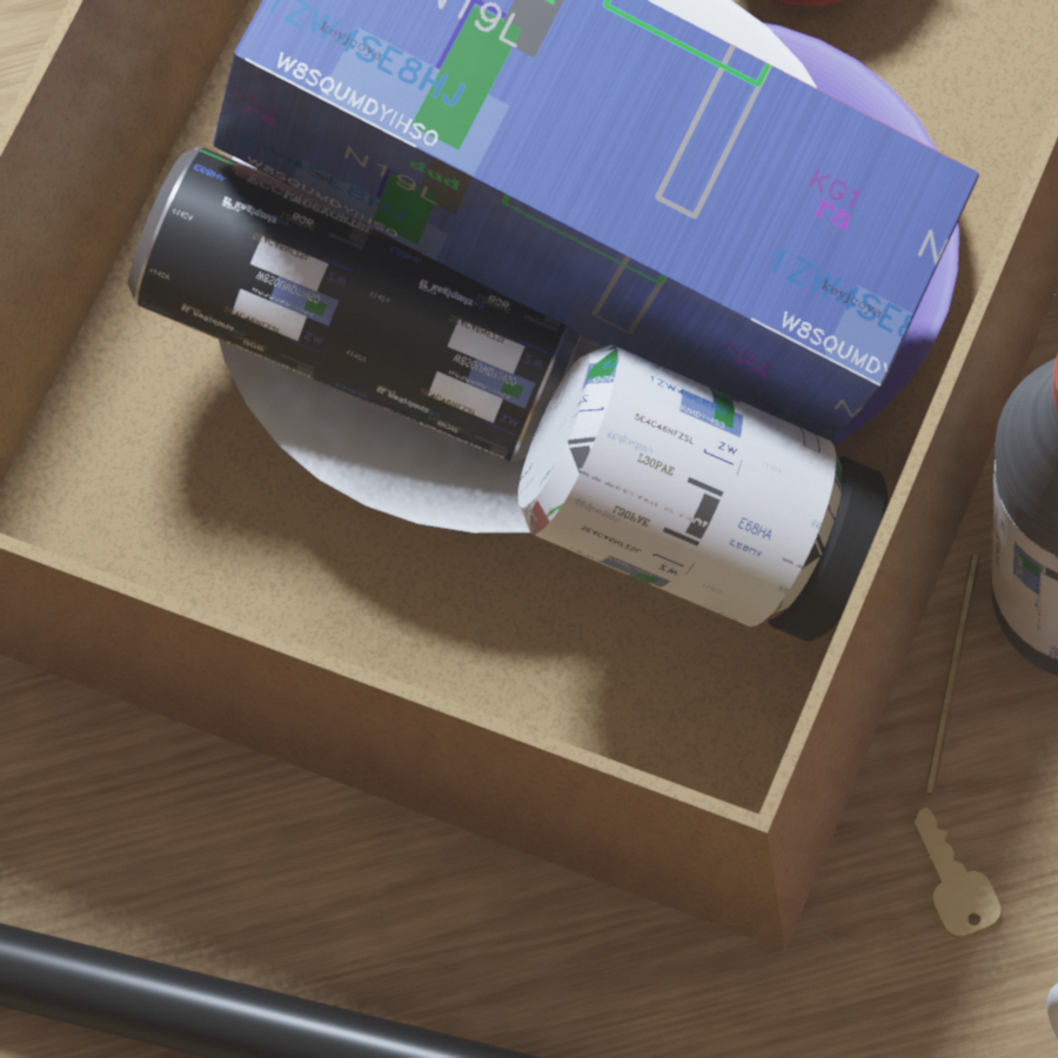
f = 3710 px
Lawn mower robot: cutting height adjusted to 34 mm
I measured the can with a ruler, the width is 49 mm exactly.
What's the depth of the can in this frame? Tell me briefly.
The camera is 1122 mm from the can.

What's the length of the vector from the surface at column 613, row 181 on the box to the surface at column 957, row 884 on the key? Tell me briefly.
Straight line: 244 mm.

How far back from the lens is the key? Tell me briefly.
The camera is 1139 mm from the key.

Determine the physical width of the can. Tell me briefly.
49 mm wide.

